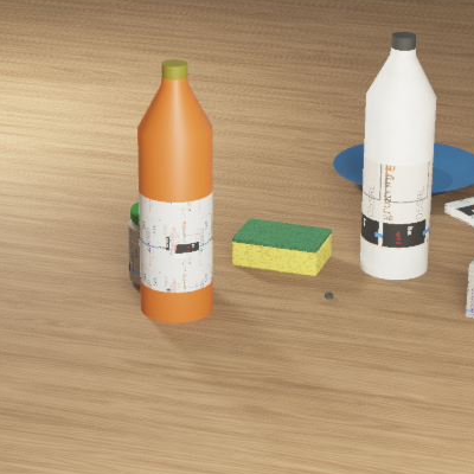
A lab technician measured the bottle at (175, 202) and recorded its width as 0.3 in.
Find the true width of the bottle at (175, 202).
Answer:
It looks closer to 0.3 feet, so I'd double-check that 0.3 in.
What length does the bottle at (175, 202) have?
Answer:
1 foot
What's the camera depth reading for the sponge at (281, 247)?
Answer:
7.3 feet
